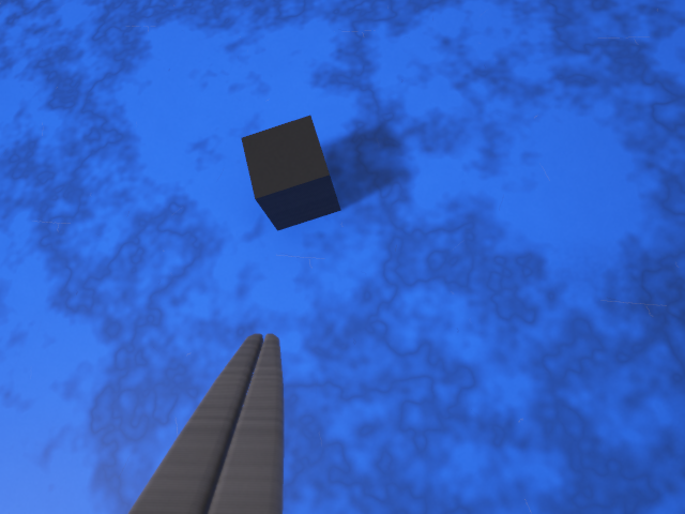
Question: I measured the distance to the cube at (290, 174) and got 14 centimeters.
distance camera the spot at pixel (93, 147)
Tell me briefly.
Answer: Depth: 19.3 centimeters.

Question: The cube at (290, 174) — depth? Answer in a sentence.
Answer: That's given as 14 centimeters.

